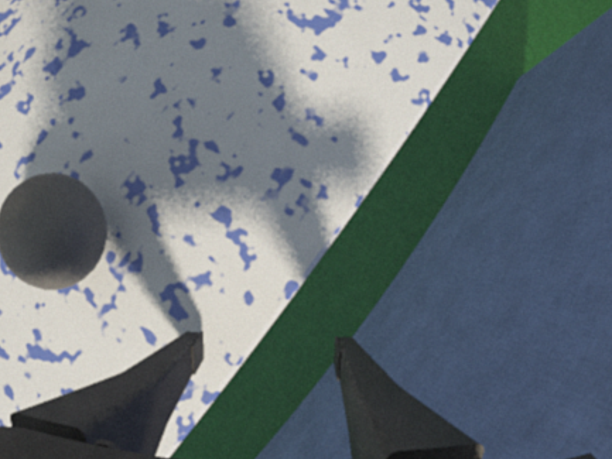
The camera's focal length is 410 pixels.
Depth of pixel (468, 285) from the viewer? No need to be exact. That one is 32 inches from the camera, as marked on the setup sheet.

32 inches

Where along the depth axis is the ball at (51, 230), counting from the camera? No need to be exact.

5 inches

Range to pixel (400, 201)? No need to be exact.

54 inches

